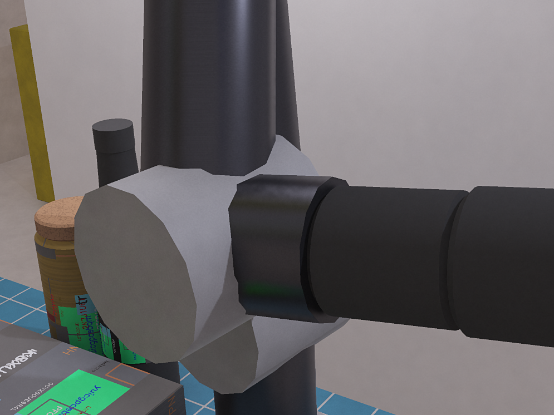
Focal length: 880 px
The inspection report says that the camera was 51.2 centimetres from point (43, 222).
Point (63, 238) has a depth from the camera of 50.9 centimetres.
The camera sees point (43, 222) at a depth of 51.2 centimetres.
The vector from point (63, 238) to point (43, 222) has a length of 1.6 centimetres.
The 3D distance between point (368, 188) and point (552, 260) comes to 6.7 centimetres.
